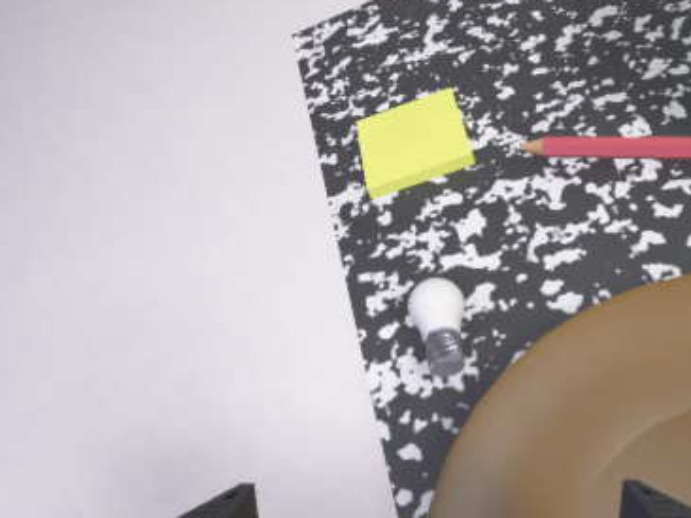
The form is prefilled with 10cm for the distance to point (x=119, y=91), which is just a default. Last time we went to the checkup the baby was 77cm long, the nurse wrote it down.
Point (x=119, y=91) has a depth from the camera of 48cm.
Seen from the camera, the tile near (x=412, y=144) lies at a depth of 31cm.
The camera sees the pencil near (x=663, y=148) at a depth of 24cm.
